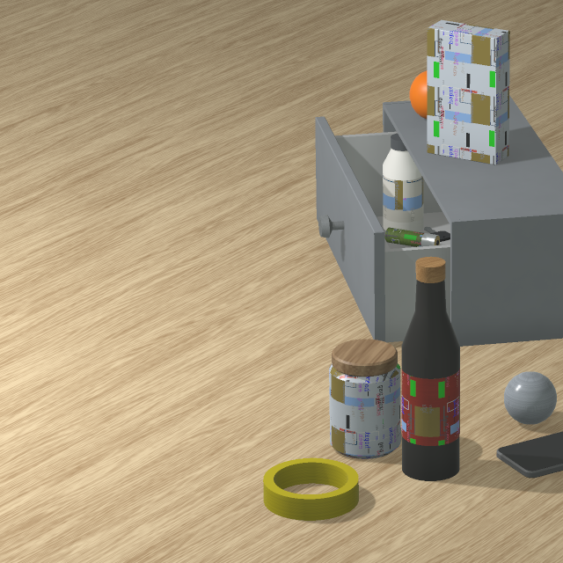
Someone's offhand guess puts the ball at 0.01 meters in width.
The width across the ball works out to 0.06 meters.
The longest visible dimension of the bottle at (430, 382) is 0.24 meters.
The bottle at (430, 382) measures 0.06 meters across.
